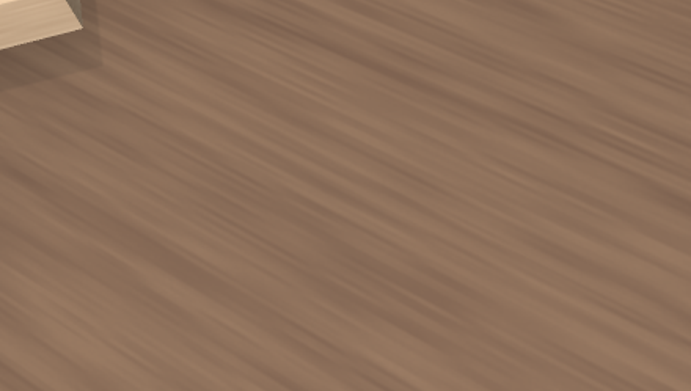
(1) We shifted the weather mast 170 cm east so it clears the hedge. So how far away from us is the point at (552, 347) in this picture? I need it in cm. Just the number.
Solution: 14.7
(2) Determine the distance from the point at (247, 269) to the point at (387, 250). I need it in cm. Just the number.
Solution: 2.5
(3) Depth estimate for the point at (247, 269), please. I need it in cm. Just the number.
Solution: 15.6
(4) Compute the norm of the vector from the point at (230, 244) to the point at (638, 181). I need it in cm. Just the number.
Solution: 7.2
